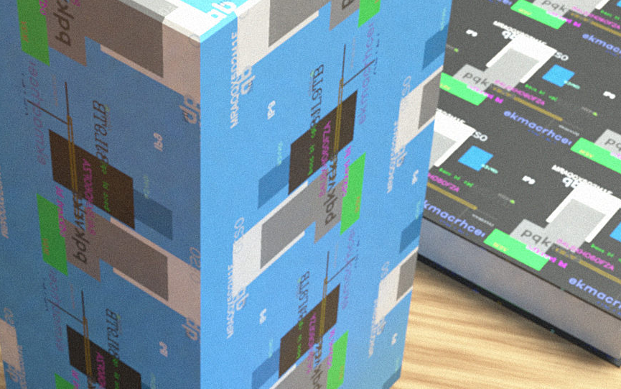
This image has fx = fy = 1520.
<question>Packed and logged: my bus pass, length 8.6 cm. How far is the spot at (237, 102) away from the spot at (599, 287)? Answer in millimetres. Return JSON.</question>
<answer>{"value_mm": 184}</answer>
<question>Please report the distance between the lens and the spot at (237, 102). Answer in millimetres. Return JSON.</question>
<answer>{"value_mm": 282}</answer>
